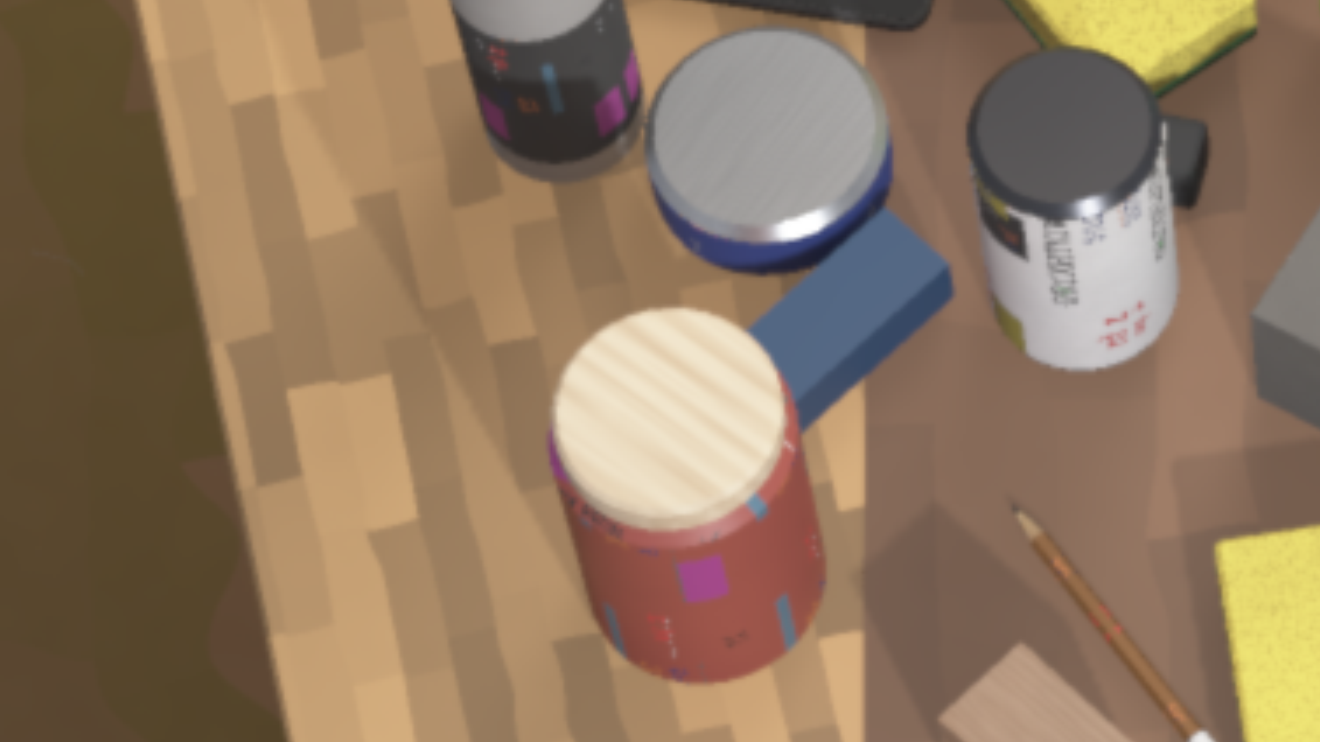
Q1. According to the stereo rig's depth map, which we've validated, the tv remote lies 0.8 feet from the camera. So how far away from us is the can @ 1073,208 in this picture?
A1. 7.9 feet

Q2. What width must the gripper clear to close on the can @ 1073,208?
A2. 0.2 feet

